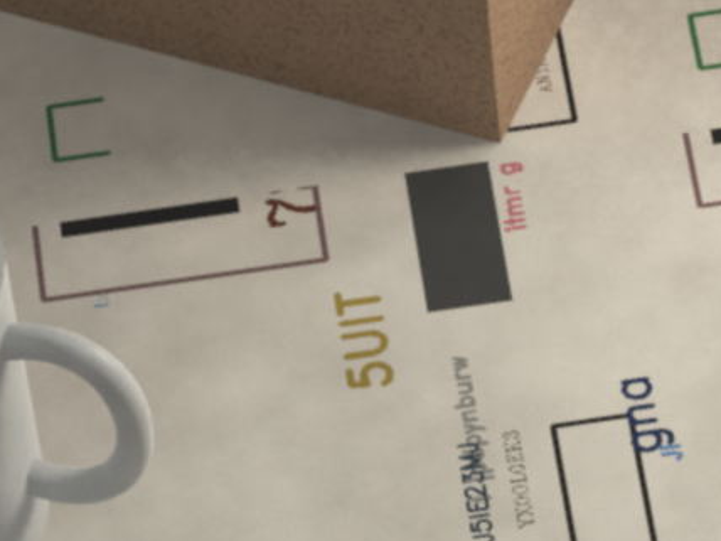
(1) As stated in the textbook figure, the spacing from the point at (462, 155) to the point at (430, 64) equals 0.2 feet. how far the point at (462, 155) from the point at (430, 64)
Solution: 0.2 feet
